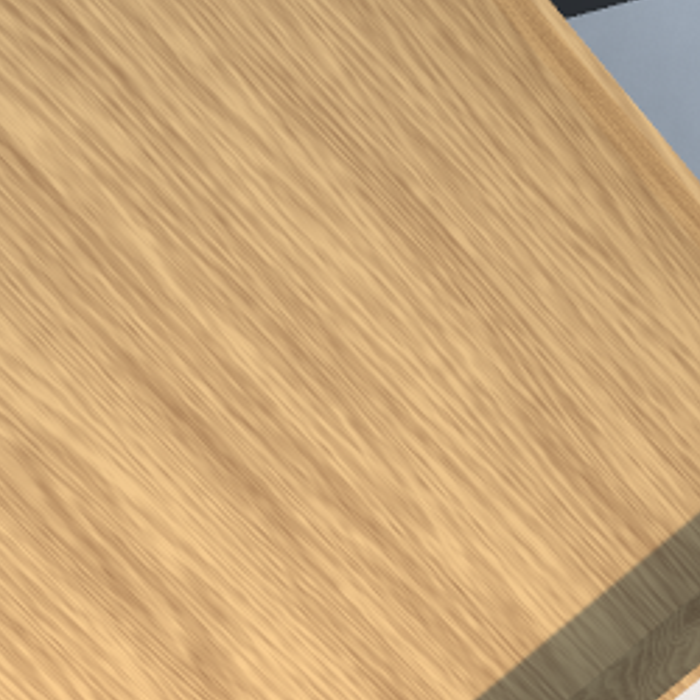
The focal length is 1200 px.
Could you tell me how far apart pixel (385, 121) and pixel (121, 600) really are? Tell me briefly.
Close to 165 millimeters.
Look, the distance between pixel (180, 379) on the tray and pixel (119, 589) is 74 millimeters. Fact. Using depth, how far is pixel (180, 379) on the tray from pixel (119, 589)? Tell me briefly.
Straight line: 74 millimeters.
